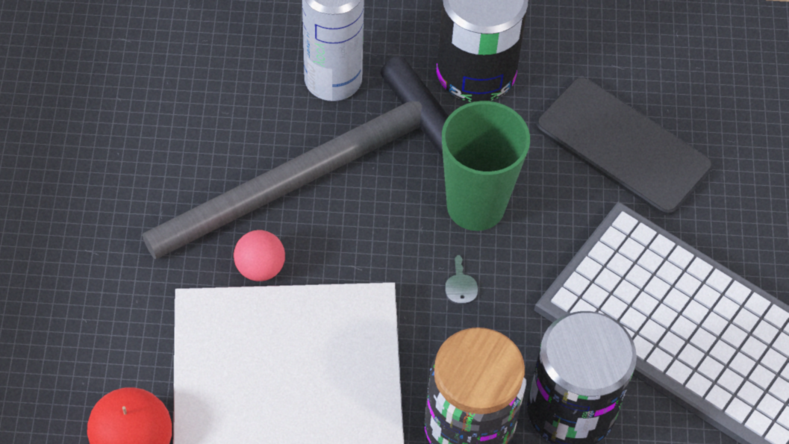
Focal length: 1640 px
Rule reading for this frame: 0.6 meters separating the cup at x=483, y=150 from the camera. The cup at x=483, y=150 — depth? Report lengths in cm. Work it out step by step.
Distance from the camera = 60.0 cm (from the question)
Answer: 60.0 cm
